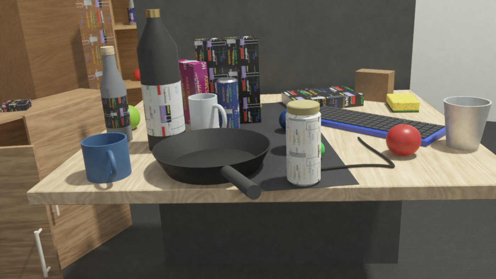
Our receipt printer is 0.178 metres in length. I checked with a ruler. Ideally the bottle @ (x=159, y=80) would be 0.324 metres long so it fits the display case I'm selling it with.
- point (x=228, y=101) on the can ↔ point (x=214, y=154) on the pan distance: 0.181 metres
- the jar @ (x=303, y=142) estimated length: 0.152 metres
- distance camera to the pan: 0.956 metres
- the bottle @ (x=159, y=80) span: 0.276 metres
